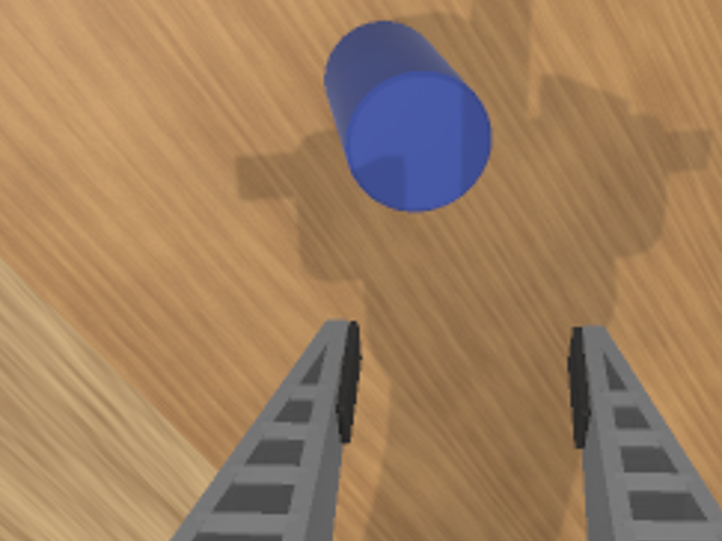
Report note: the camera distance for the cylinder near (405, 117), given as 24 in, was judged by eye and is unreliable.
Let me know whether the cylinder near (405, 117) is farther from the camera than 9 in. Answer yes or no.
No
